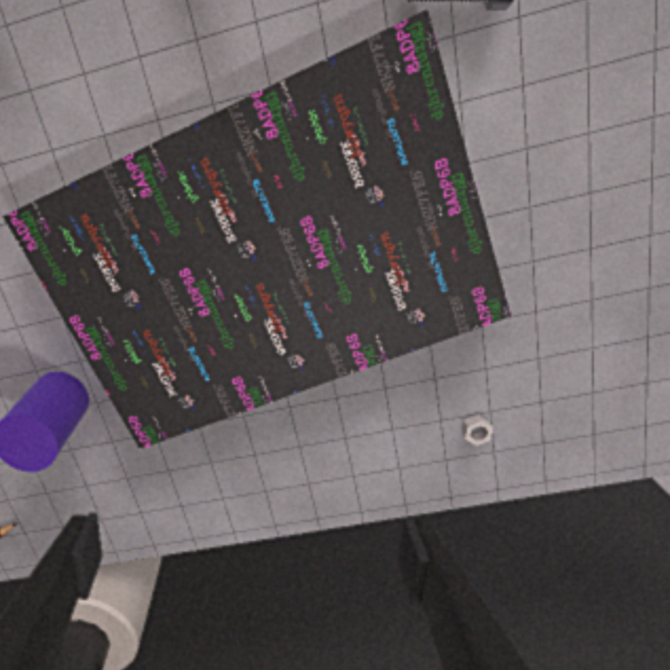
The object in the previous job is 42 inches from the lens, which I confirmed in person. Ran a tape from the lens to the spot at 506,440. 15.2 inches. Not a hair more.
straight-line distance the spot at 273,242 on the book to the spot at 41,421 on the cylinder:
6.5 inches
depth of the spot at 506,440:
15.2 inches
